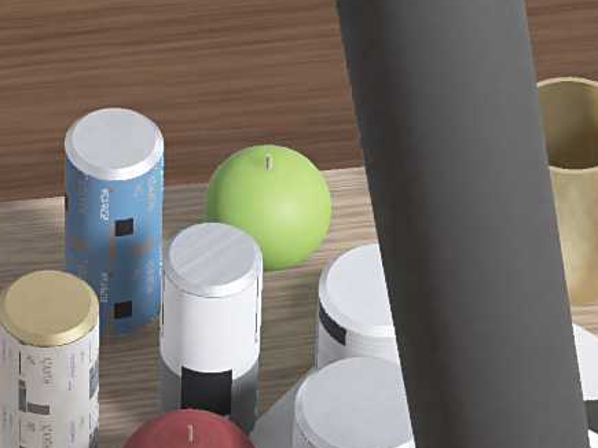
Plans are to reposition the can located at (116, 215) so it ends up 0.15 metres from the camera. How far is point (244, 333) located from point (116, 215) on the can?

approximately 0.1 metres

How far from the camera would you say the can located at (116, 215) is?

approximately 3.21 metres

